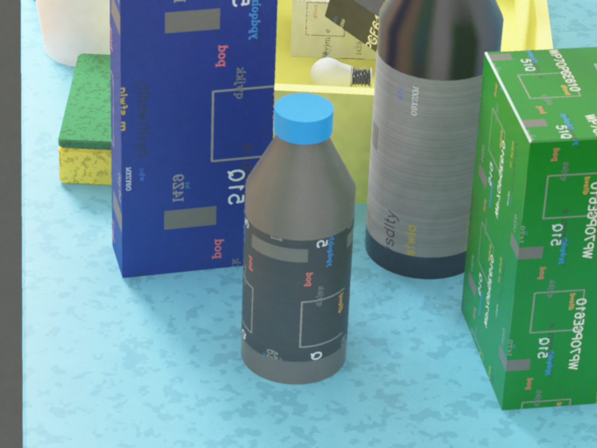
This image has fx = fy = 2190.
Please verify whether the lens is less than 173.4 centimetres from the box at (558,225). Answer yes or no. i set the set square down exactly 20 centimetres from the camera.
yes
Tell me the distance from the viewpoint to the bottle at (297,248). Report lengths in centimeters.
I'd estimate 112 centimetres.
